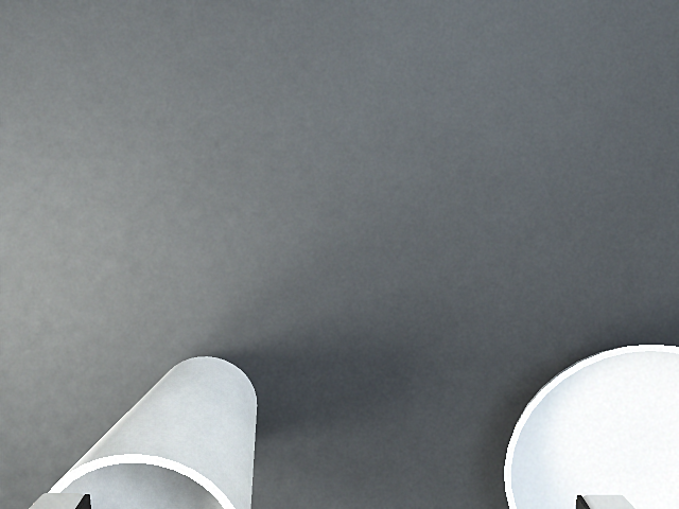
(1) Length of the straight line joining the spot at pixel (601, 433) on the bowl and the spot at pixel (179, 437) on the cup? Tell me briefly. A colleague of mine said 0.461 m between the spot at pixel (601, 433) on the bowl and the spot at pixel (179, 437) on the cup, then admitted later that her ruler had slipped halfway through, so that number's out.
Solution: 0.21 m
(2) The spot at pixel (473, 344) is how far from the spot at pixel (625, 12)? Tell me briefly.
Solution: approx 0.163 m
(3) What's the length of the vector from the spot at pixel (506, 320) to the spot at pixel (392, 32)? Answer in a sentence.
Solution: My estimate is 0.145 m.
